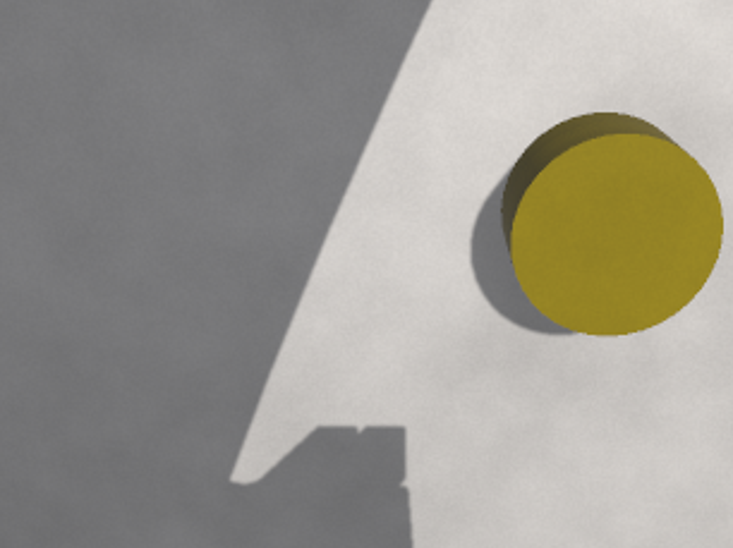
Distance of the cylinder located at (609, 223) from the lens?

191mm from the camera.

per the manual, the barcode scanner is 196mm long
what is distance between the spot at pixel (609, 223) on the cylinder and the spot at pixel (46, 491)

Just about 161mm.

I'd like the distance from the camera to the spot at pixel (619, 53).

The depth is 200mm.

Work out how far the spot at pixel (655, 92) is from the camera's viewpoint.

About 203mm.

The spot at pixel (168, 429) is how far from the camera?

Estimated at 238mm.

